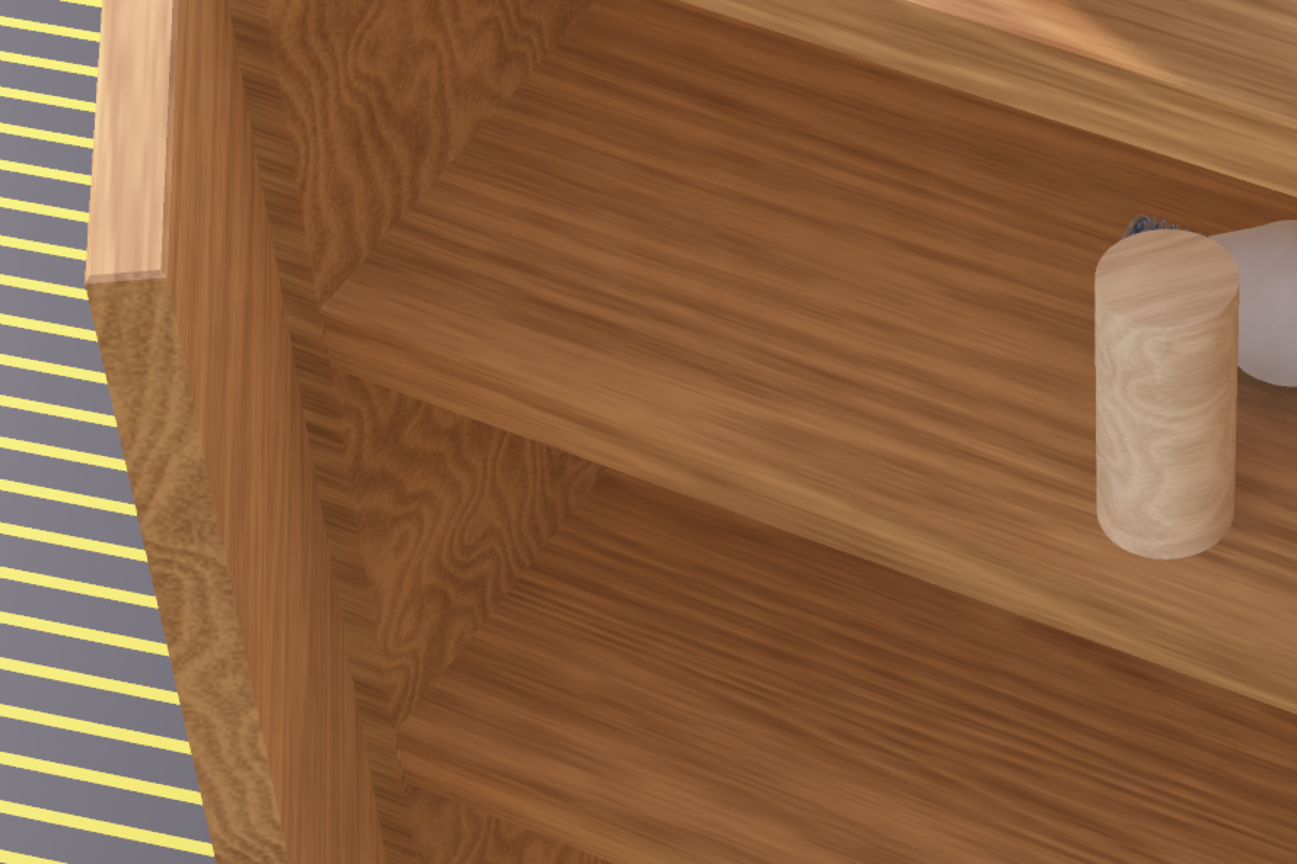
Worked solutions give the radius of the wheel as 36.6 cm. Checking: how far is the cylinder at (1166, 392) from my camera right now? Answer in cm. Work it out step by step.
Real span ≈ 2.7 cm
Endpoints: (1096, 394), (1236, 394)
Span in pixels = 1236 - 1096 = 140 px
Focal length ≈ 4520 px
Depth = focal length · real span / span in pixels = 4520 · 2.7 / 140 = 87.2 cm
